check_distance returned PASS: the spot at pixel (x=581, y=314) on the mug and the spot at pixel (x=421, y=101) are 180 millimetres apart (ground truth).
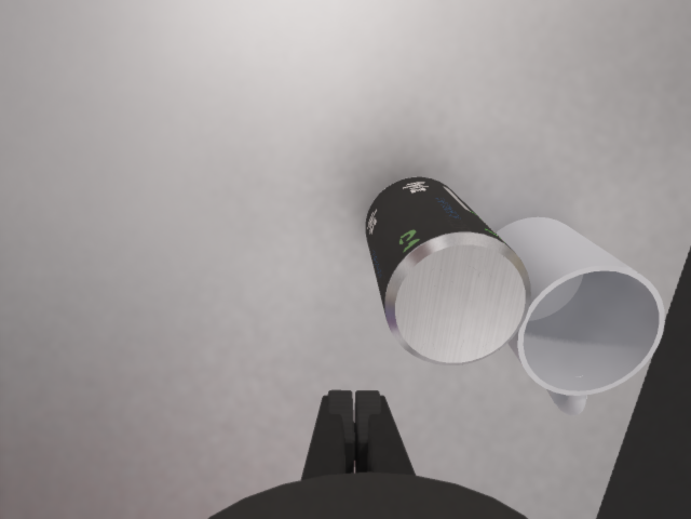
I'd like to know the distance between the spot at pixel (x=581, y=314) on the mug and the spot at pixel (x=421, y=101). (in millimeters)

It comes to 180 millimetres.

